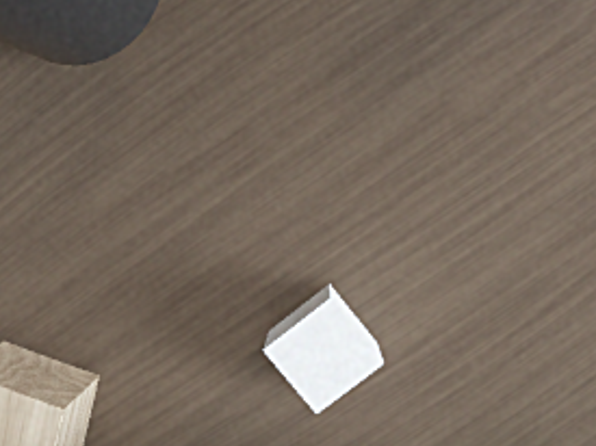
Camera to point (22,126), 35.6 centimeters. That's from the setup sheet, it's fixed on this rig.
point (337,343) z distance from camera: 32 centimeters
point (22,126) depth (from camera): 35.6 centimeters
